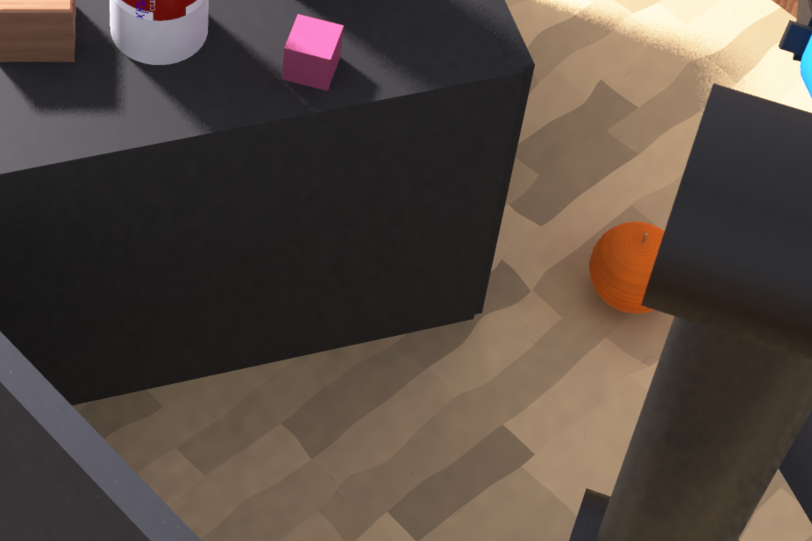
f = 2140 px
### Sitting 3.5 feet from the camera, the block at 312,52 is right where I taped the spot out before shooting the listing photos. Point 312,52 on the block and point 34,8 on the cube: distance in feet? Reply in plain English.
As the crow flies, point 312,52 on the block to point 34,8 on the cube is 0.5 feet.

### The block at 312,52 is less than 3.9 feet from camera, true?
Yes.

